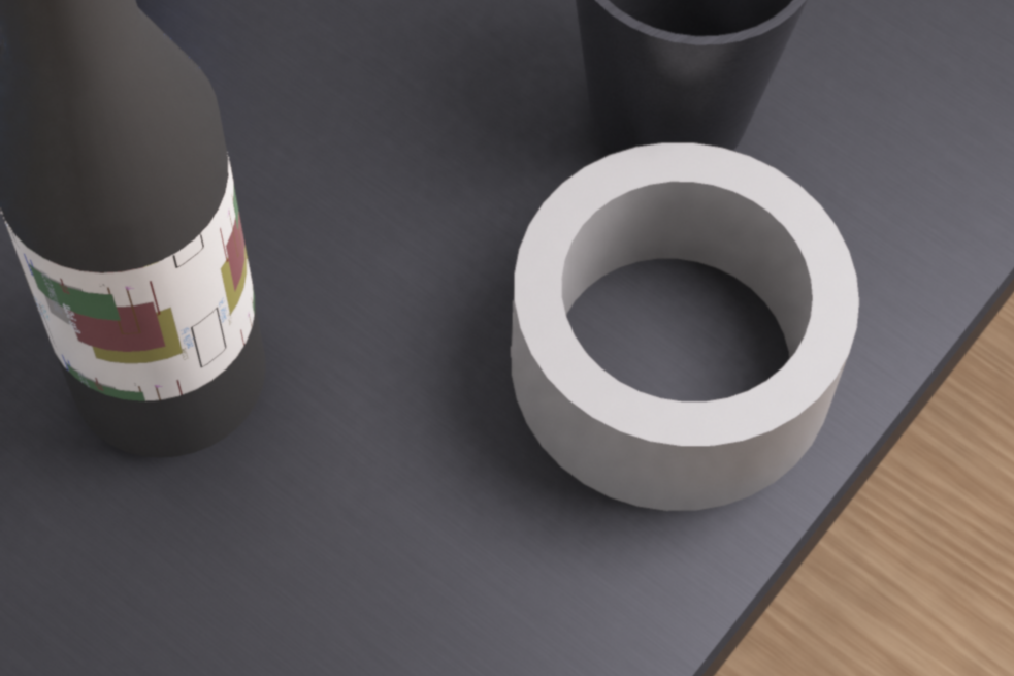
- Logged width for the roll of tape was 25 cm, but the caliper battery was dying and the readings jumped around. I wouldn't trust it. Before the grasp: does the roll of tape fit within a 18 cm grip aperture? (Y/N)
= Y
